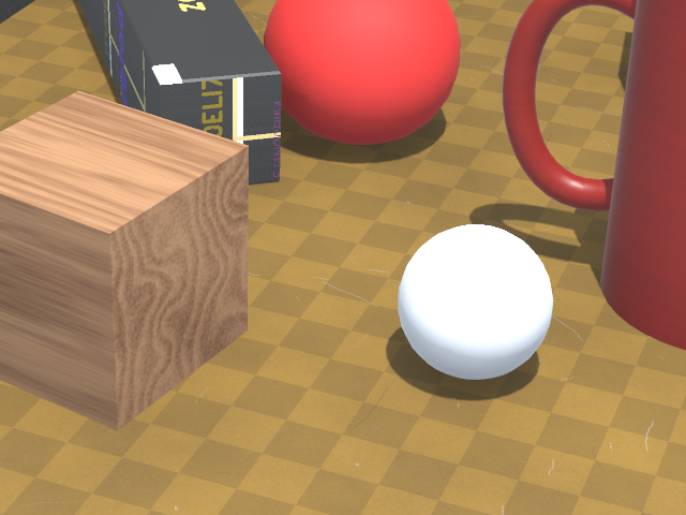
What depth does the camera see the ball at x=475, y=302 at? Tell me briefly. Estimated at 447 mm.
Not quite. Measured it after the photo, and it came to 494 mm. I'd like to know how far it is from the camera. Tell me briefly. Using the given value, 494 mm.
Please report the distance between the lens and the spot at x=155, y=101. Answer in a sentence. The depth is 610 mm.
